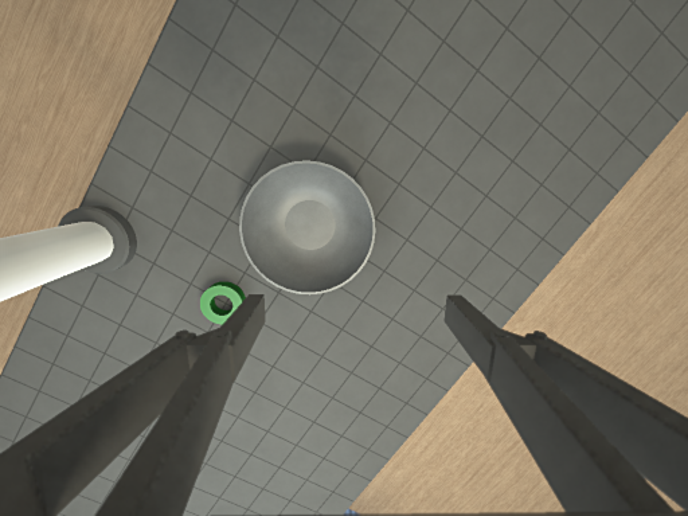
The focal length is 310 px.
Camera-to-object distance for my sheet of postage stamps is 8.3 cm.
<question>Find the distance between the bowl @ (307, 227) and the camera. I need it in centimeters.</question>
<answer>42.5 cm</answer>
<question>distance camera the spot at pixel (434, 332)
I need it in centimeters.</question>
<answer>48.3 cm</answer>
